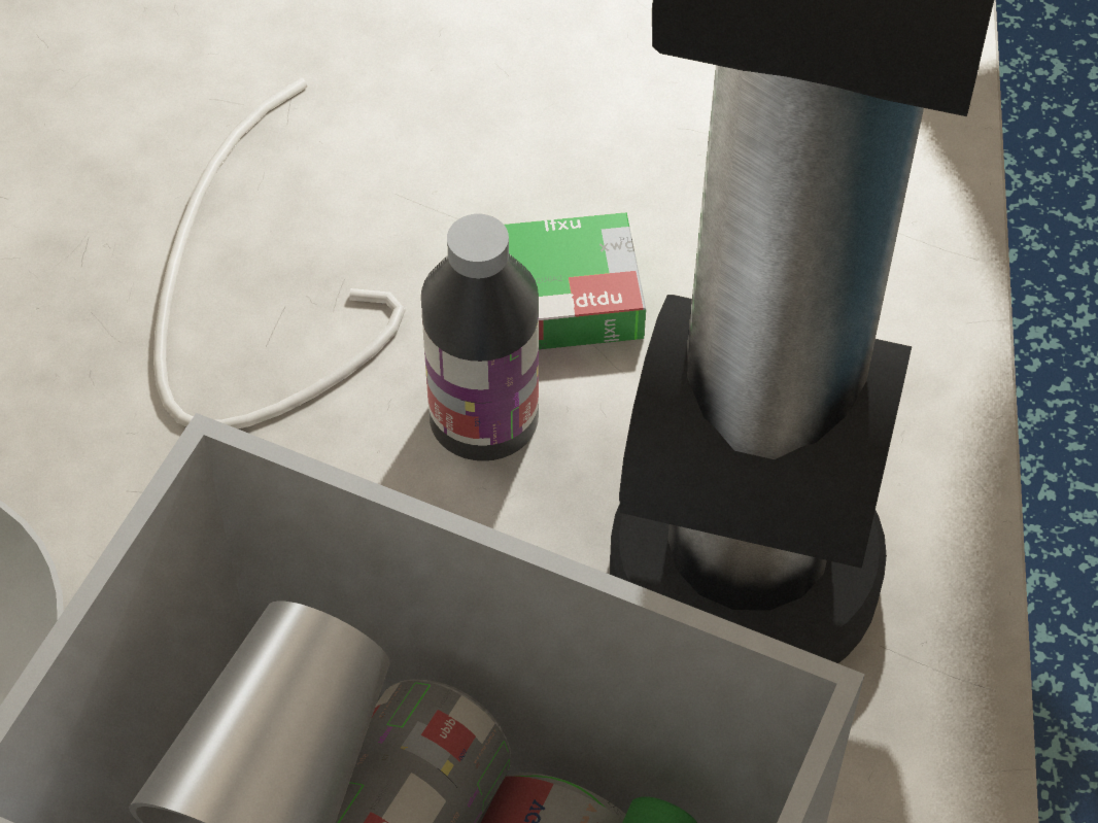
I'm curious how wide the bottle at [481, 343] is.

Approx. 2.3 inches.

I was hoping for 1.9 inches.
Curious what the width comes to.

Approx. 2.3 inches.

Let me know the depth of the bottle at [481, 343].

Approx. 43.7 inches.

